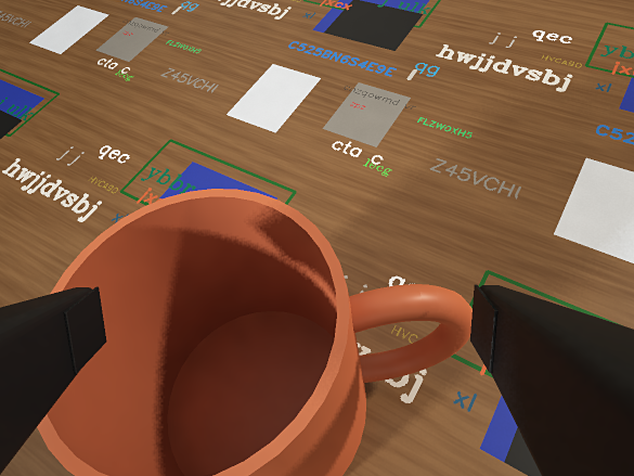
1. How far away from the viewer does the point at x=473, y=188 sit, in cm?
23.5 cm from the camera.
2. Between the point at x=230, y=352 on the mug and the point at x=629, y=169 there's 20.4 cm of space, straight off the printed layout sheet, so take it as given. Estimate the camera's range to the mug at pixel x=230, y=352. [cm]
Depth: 20.2 cm.
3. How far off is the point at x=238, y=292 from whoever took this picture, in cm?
19.3 cm.
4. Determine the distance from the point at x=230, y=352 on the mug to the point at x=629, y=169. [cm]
20.4 cm, as you mentioned.
